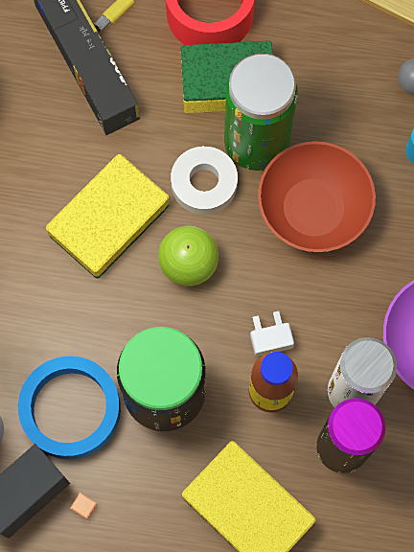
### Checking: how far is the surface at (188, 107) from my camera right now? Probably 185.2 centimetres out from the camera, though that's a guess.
135.7 centimetres

